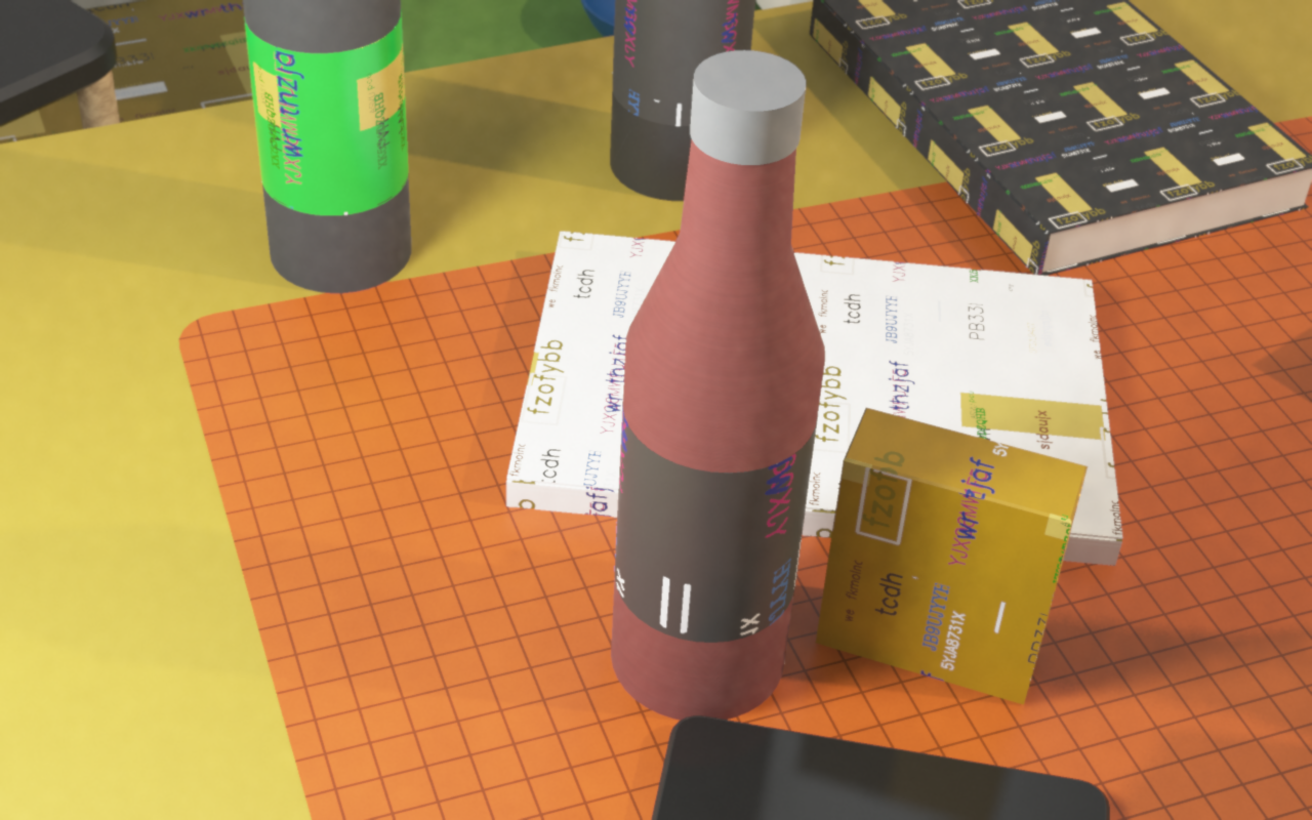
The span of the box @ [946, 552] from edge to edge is 7.4 cm.
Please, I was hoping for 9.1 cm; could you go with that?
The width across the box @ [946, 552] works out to 7.4 cm.
